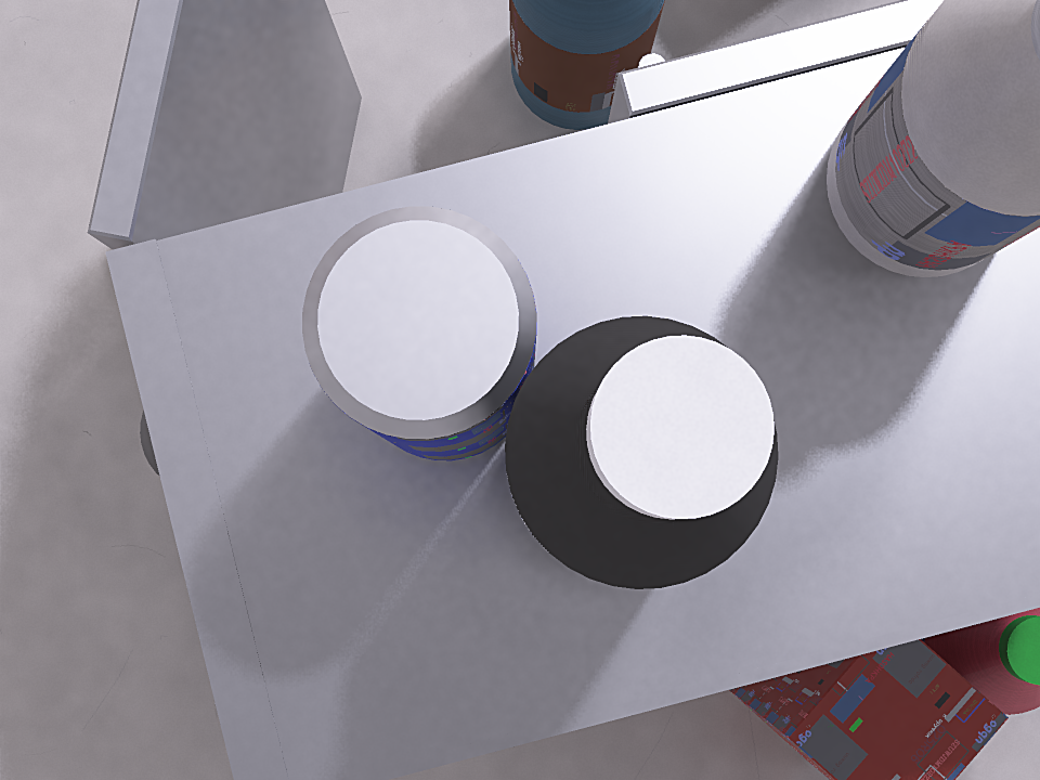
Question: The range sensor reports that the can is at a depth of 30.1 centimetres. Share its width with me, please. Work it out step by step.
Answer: Distance = 30.1 cm, as given
Opposite edges: (310, 282), (530, 372)
Size in pixels = √((530 − 310)² + (372 − 282)²) = 238 px
Focal length ≈ 1650 px
Actual size = distance × size in pixels / focal length = 30.1 × 238 / 1650 = 4.3 cm
